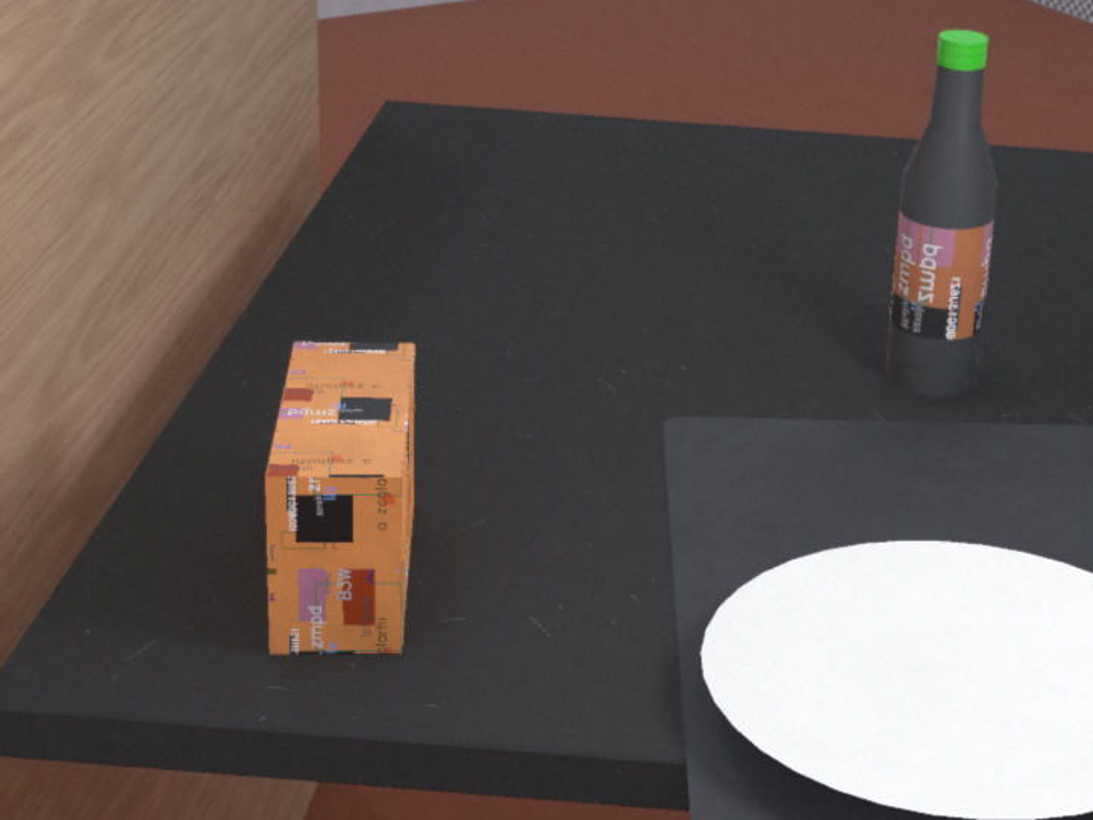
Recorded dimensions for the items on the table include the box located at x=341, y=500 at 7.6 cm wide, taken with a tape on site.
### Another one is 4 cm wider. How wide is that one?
11.6 cm.

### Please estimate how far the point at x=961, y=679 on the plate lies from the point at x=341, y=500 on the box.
32.1 cm.

